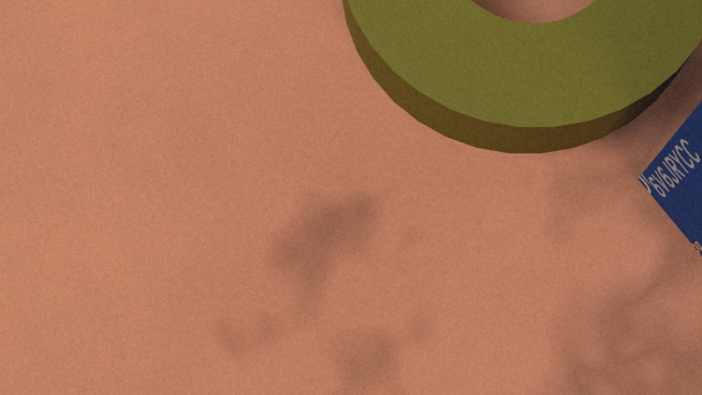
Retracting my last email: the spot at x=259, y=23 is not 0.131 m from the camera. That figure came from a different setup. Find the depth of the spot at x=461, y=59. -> The spot at x=461, y=59 sits about 0.227 m away.
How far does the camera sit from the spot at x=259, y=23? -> Its depth is about 0.25 m.
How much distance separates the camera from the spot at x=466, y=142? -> Roughly 0.242 m from the viewpoint.
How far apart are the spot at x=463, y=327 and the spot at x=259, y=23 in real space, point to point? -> Just about 0.07 m.
